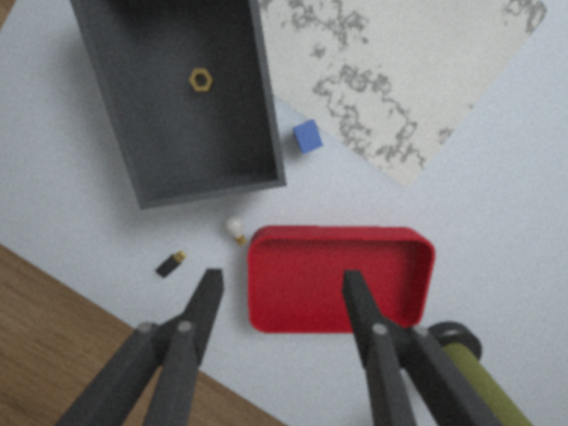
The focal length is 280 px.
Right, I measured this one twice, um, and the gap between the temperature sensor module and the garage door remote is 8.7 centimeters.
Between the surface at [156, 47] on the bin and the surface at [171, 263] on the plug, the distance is 23.1 centimeters.
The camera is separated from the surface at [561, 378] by 43 centimeters.
